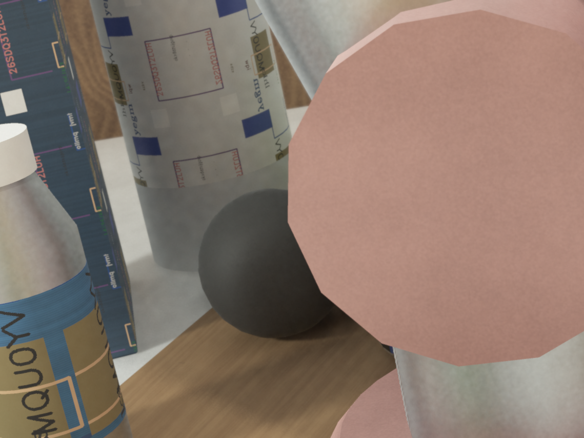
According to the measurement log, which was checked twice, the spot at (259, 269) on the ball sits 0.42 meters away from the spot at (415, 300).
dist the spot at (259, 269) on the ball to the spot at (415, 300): 0.42 meters.
